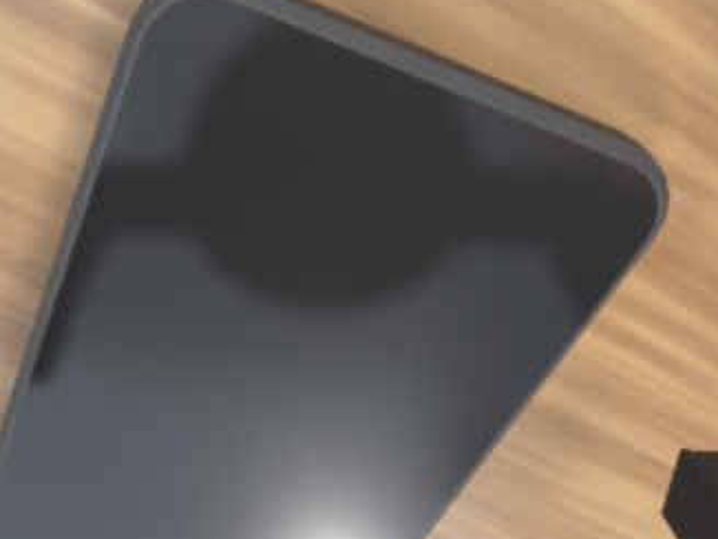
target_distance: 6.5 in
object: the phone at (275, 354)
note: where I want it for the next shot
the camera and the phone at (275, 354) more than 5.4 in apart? nope
